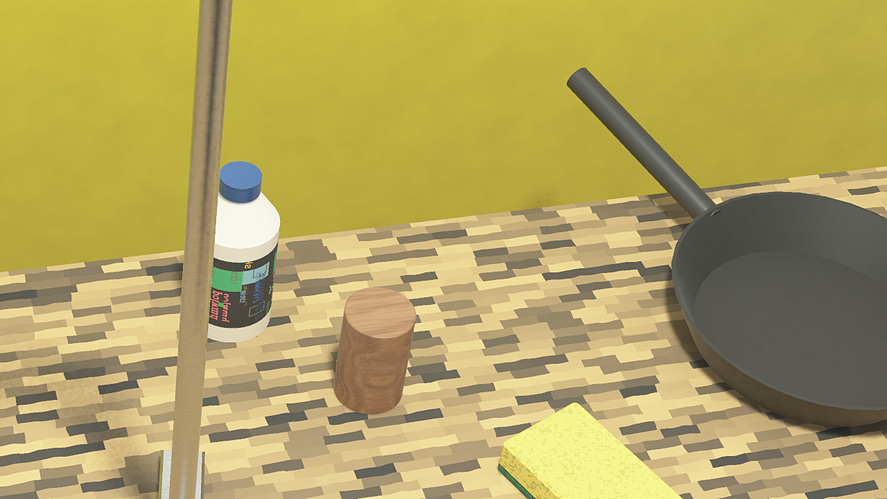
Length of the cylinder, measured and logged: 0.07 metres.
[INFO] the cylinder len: 0.07 metres.
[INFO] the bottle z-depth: 1 metre.
